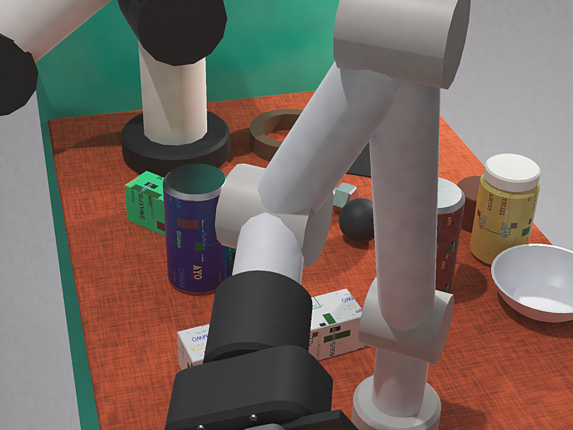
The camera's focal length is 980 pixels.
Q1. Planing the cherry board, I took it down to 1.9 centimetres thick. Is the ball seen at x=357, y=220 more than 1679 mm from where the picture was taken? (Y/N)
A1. N

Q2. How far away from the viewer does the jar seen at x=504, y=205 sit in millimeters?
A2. 1011 mm

